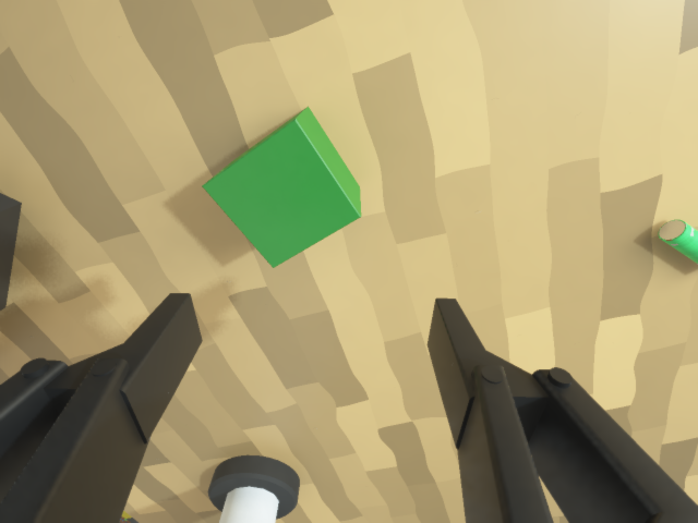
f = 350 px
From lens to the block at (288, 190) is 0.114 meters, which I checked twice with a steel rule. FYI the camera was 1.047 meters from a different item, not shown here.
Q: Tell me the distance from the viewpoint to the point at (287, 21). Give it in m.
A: 0.119 meters.
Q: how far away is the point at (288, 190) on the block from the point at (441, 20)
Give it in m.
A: 0.078 meters.
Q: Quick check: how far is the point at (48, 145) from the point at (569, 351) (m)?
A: 0.269 meters.
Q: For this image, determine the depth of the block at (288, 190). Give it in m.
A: 0.114 meters.
